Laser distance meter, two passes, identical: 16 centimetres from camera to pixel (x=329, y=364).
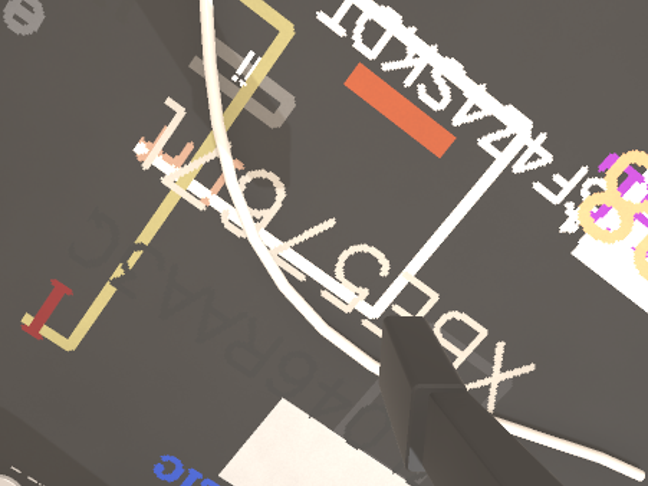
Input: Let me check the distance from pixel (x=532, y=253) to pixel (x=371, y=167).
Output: 4.7 centimetres
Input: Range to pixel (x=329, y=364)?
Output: 16 centimetres
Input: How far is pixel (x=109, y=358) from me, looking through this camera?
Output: 15.7 centimetres
